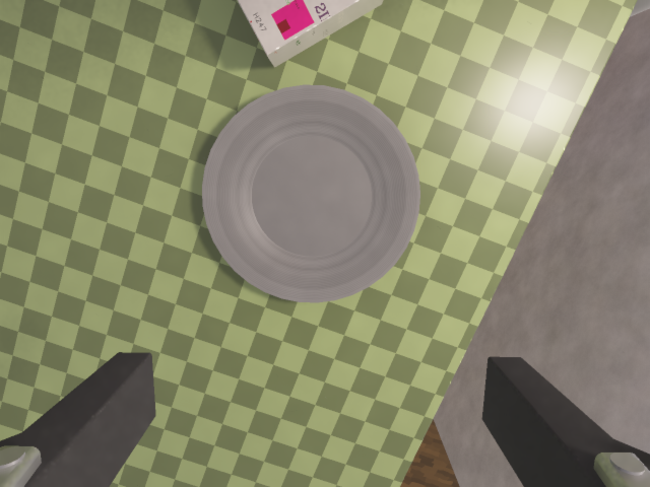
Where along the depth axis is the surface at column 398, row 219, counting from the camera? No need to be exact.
around 41 cm
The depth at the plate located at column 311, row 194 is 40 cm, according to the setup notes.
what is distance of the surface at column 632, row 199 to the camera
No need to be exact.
around 70 cm
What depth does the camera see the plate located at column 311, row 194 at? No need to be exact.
40 cm
